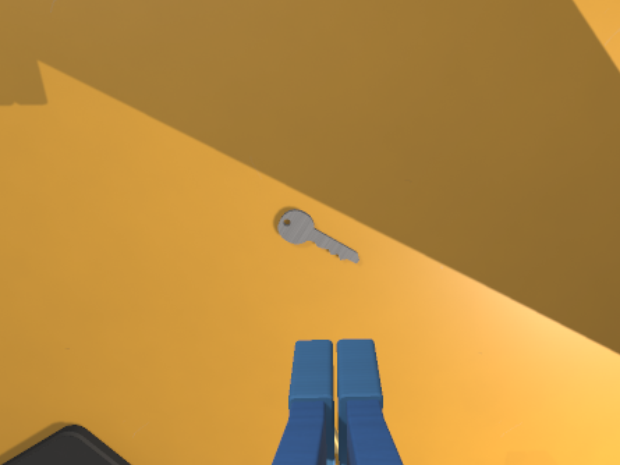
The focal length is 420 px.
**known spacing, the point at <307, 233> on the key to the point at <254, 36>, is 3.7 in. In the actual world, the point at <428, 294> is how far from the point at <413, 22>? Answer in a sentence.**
It comes to 5.5 in.

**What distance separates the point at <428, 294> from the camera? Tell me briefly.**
Depth: 9.1 in.

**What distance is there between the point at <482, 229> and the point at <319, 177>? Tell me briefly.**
3.6 in

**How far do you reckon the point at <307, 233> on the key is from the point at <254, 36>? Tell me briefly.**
According to the information above, 3.7 in.

